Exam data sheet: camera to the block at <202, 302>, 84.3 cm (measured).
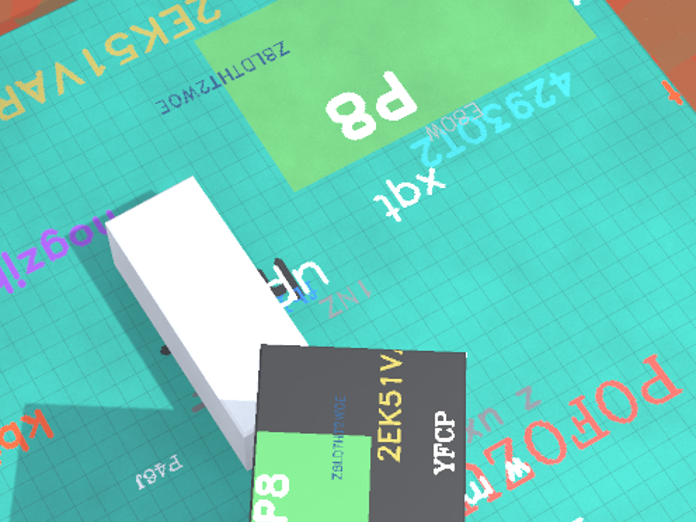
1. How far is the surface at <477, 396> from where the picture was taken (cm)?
87.7
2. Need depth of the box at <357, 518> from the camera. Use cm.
62.2
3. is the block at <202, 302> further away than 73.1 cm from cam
Yes.
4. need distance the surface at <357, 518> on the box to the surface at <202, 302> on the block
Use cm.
24.4
